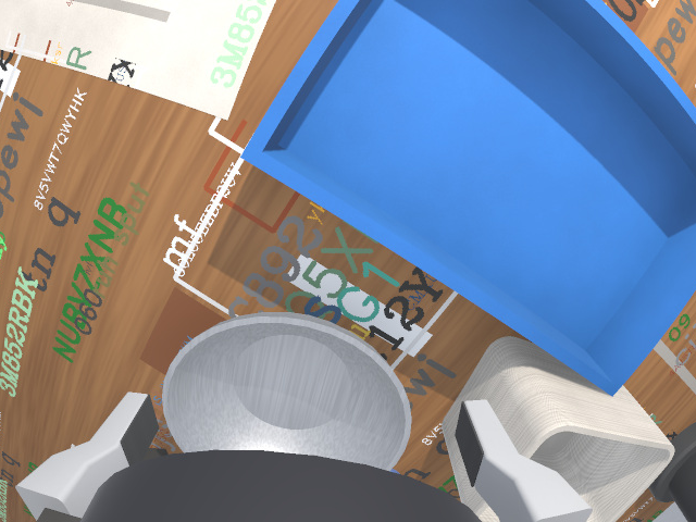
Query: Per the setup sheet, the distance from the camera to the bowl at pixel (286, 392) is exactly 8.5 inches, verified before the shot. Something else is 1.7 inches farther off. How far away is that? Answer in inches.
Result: That would be 10.2 inches.
